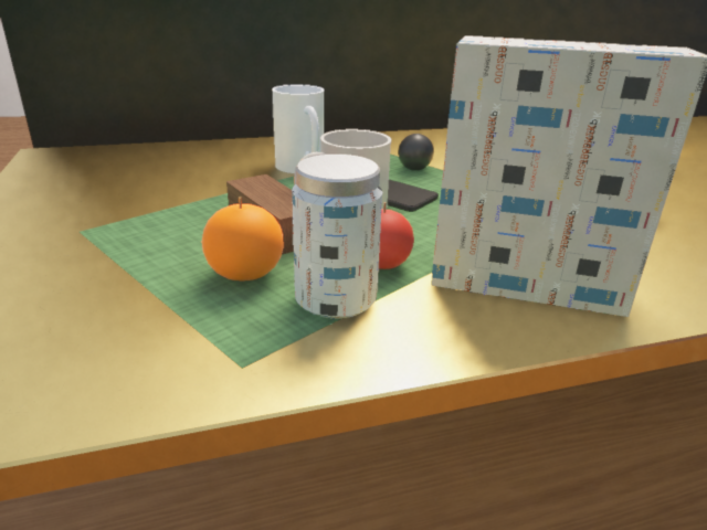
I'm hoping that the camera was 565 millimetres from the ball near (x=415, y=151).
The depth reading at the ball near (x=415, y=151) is 776 millimetres.
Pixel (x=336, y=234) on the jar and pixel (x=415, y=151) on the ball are 405 millimetres apart.
